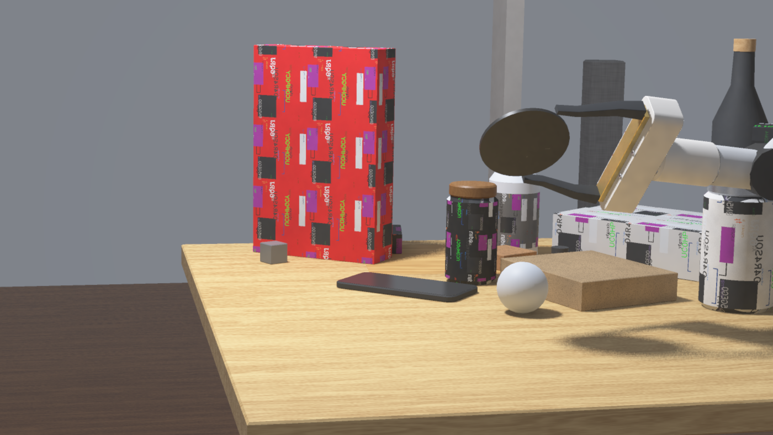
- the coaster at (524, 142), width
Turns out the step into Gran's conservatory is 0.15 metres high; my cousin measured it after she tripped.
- 0.09 metres.
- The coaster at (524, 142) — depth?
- 1.4 metres.
